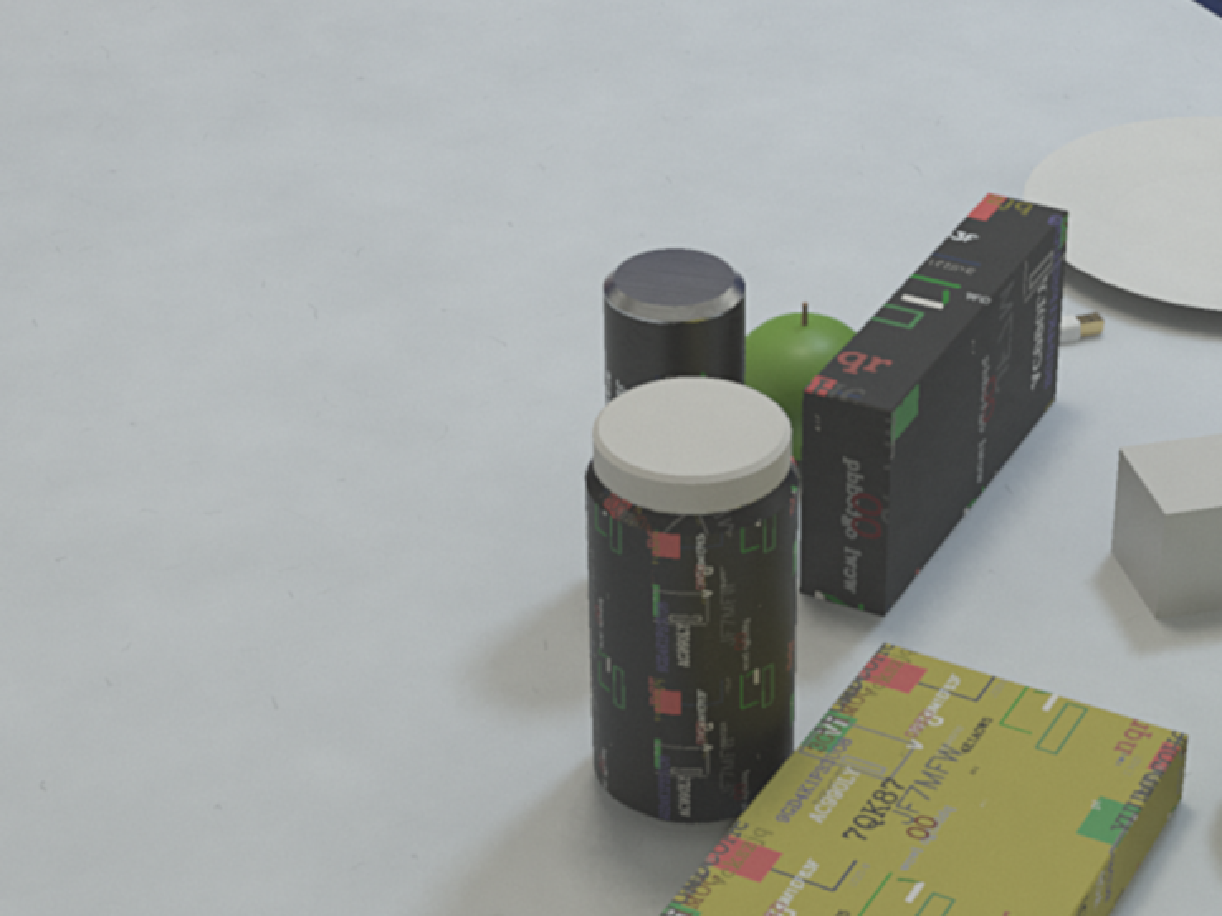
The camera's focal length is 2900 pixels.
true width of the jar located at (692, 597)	0.07 m.
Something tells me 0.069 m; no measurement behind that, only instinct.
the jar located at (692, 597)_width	0.07 m.
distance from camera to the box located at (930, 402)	1.108 m.
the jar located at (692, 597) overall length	0.155 m.
